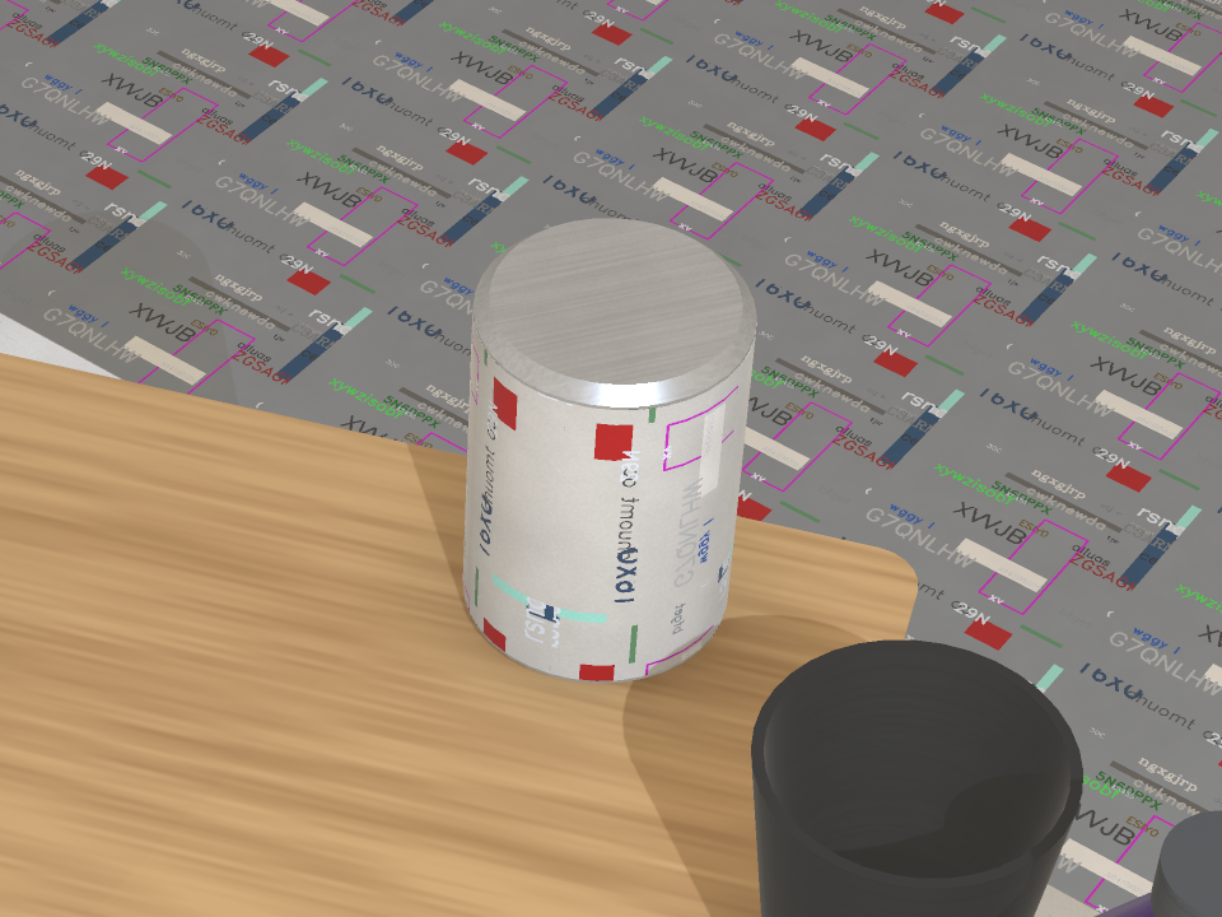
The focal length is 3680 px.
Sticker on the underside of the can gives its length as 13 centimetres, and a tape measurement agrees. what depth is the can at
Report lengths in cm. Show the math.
Actual size ~ 13.0 cm (your figure)
Opposite edges: (581, 680), (623, 220)
Size in pixels = sqrt((623 - 581)**2 + (680 - 220)**2) = 462 px
Distance from the camera = focal length * actual size / size in pixels = 3680 * 13.0 / 462 = 103.5 cm
